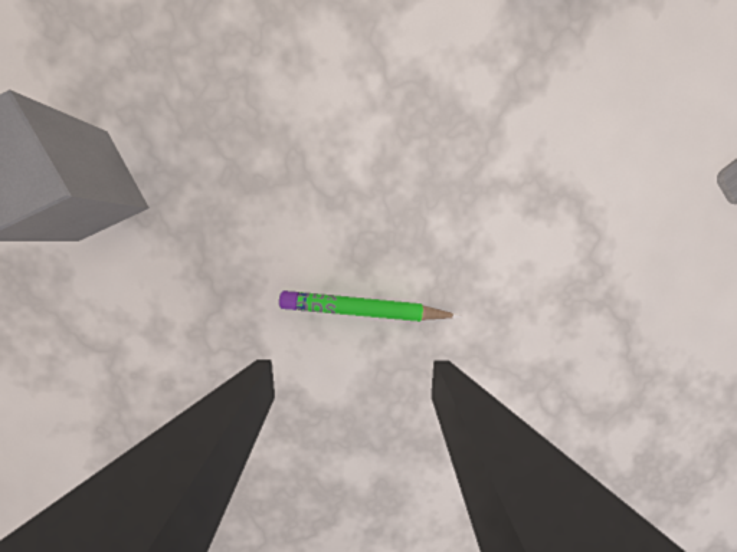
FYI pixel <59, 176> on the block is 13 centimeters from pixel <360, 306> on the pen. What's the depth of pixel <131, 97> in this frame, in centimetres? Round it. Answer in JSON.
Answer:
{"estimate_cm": 14}
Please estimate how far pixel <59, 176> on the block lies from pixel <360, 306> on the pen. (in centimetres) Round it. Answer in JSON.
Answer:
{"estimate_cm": 13}
